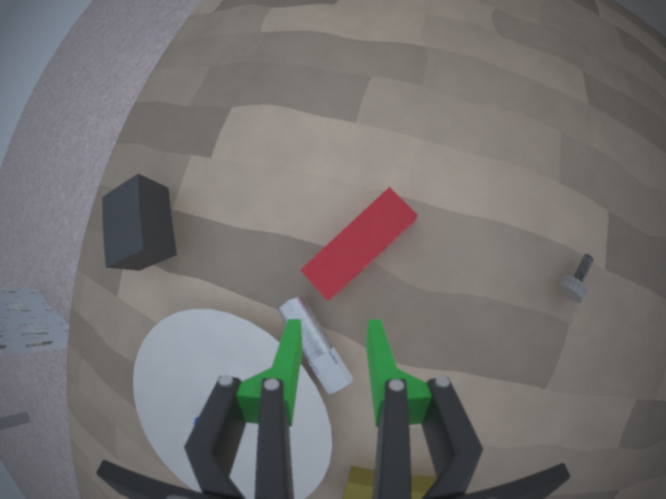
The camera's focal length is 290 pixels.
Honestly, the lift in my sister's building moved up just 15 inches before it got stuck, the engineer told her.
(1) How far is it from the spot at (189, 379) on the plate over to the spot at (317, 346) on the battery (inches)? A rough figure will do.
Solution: 5 inches
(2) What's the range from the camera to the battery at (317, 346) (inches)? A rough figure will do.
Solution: 7 inches
